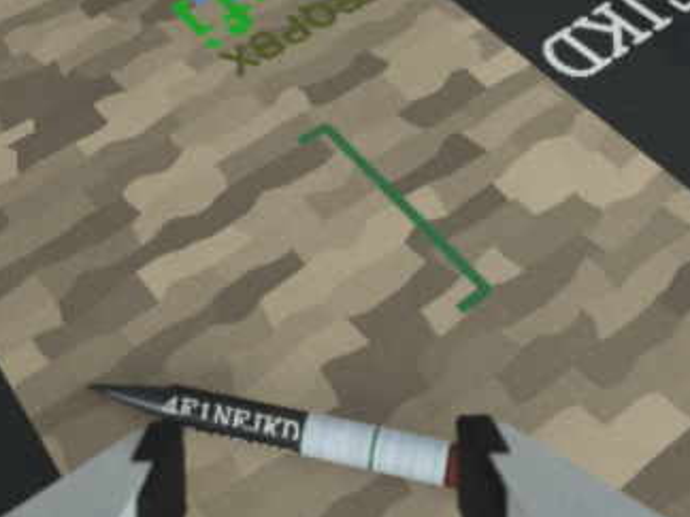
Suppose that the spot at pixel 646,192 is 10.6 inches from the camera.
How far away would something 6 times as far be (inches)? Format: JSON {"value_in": 63.6}
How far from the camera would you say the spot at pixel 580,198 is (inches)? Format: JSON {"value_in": 10.6}
